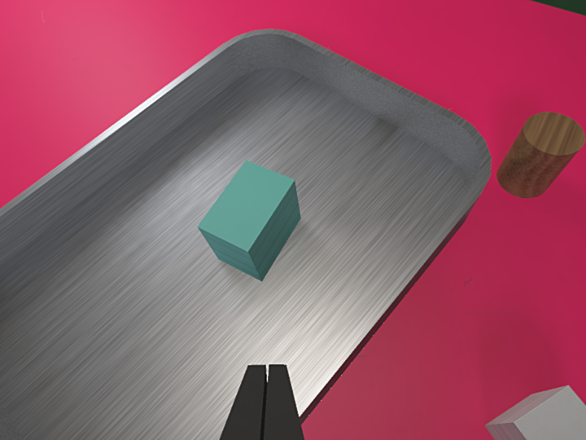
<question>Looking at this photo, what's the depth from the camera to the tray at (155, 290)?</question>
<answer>about 23.6 centimeters</answer>
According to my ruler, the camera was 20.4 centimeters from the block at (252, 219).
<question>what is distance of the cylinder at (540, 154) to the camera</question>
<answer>about 21.2 centimeters</answer>
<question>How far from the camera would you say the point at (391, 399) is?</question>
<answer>about 19.8 centimeters</answer>
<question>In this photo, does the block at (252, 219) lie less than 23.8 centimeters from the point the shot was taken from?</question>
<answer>yes</answer>
